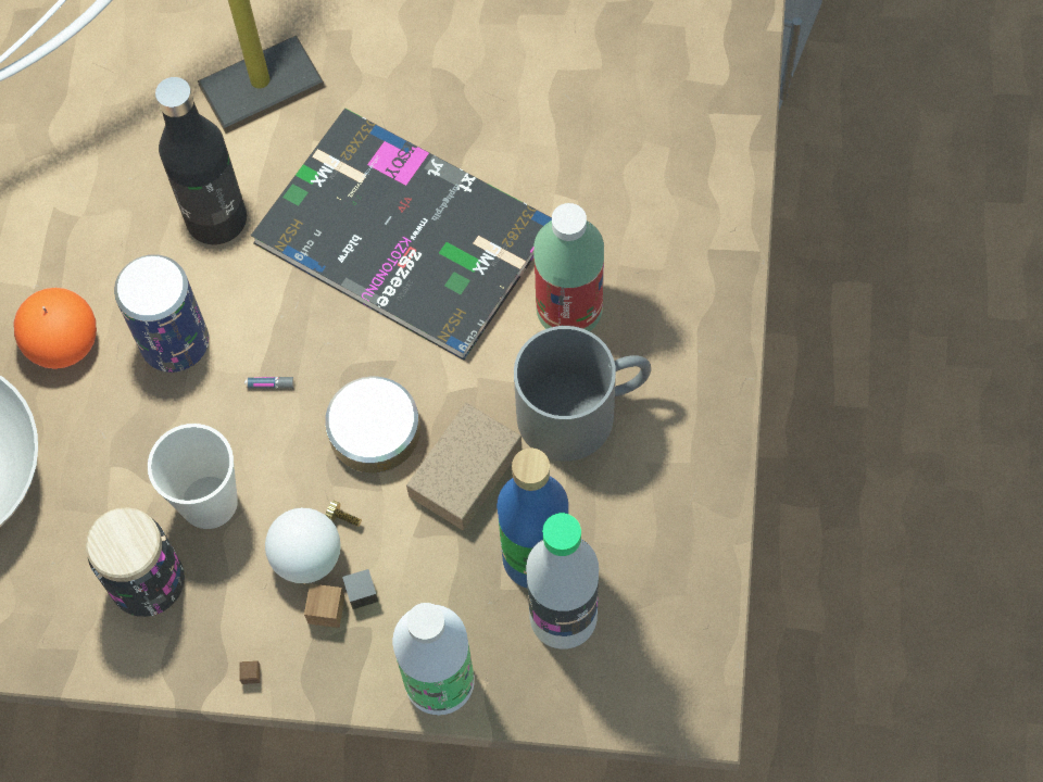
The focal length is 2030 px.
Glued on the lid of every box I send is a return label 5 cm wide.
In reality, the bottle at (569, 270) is 6 cm wide.
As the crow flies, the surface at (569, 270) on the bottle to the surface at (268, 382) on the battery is 31 cm.
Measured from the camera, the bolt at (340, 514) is 183 cm away.
